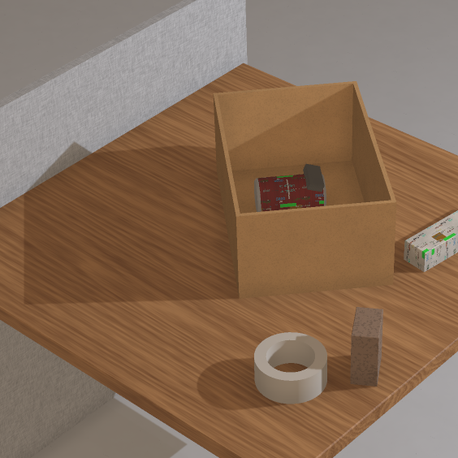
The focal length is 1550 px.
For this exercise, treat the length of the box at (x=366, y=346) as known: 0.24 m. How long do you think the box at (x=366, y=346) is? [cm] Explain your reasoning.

Physical size = 24.0 cm (given)
Answer: 24.0 cm
